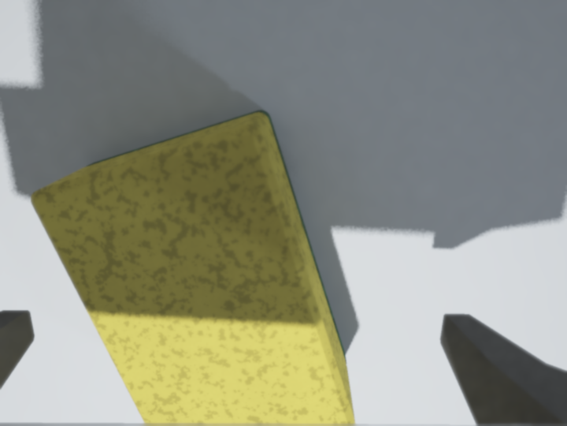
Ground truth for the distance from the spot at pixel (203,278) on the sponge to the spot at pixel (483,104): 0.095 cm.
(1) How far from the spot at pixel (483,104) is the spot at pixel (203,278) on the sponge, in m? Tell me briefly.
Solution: I think there's been a mix-up: it looks like 0.095 meters, not 0.095 cm.
